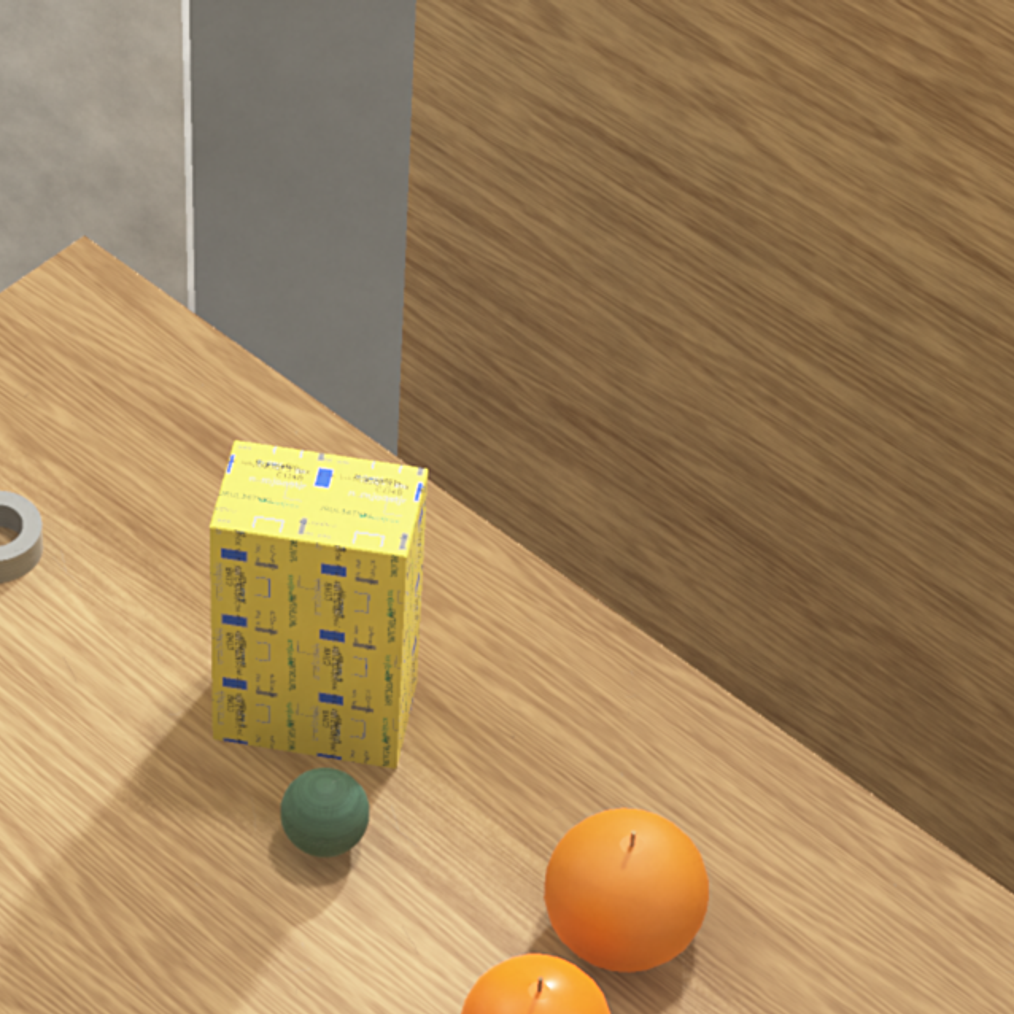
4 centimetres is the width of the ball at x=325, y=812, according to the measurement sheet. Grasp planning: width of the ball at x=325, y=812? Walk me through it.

True size = 4.0 cm, as given
So the width is 4.0 cm.
